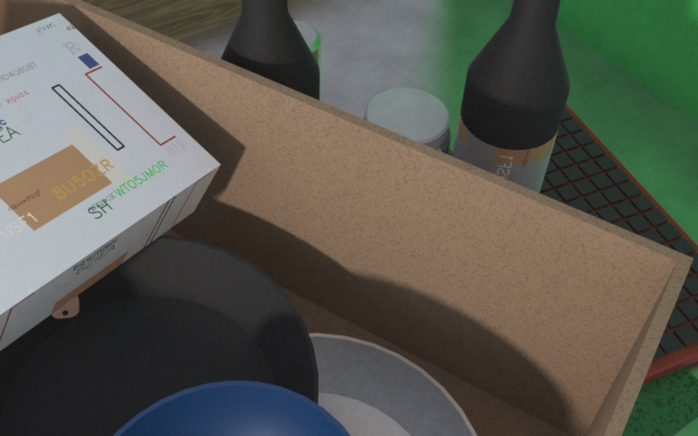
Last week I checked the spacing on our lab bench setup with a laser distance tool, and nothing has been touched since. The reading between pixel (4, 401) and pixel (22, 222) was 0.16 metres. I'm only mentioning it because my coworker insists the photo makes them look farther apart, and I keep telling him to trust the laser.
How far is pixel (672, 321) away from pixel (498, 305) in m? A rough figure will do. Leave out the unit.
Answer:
0.2
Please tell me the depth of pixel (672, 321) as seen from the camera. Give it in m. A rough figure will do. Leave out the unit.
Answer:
0.69
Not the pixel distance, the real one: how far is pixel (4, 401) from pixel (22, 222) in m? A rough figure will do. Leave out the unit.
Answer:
0.16
